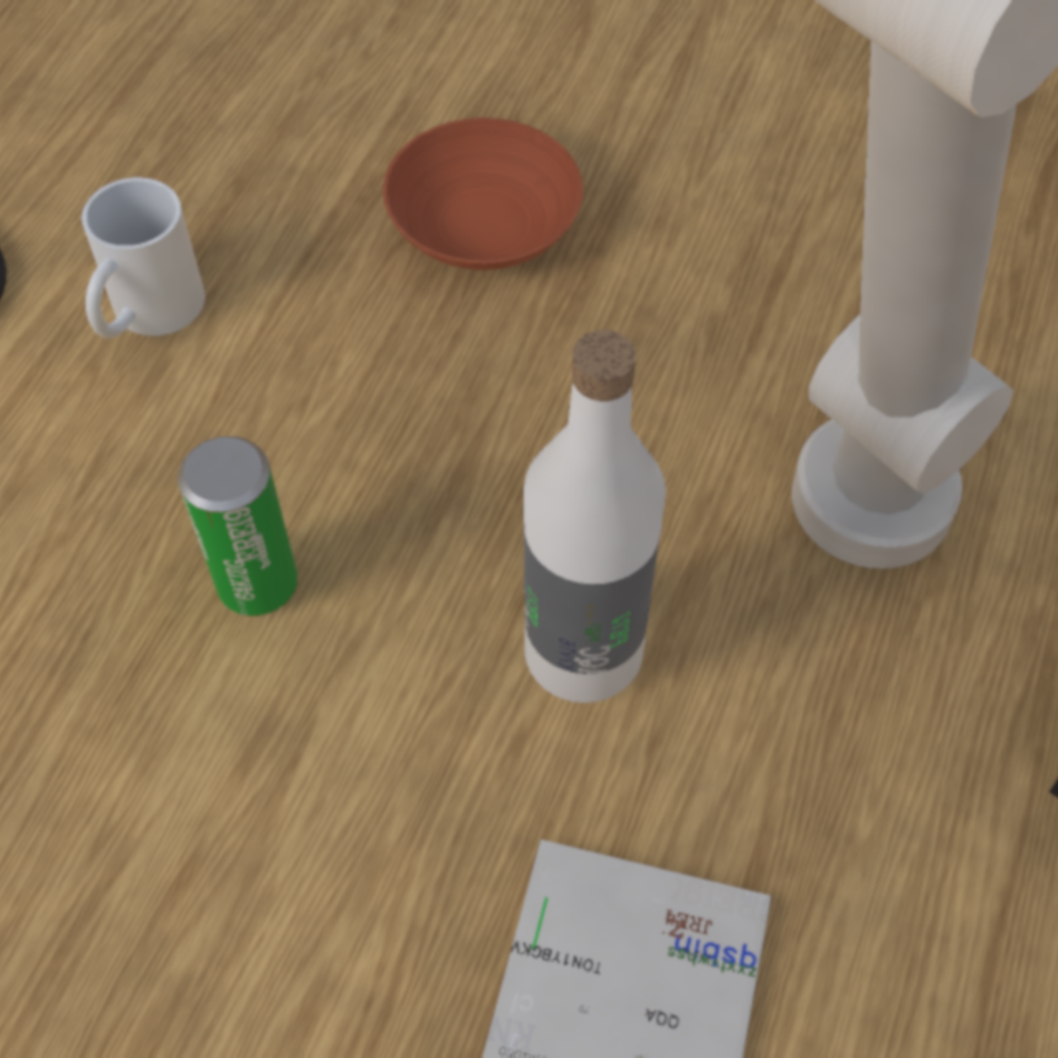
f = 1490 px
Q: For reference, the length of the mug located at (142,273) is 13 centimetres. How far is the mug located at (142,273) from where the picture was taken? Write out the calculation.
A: Real size ~ 13.0 cm (as stated)
Edges: (137, 178), (147, 335)
Size in the image = sqrt((147 - 137)**2 + (335 - 178)**2) = 157 px
Distance = focal length * real size / size in the image = 1490 * 13.0 / 157 = 123.4 cm
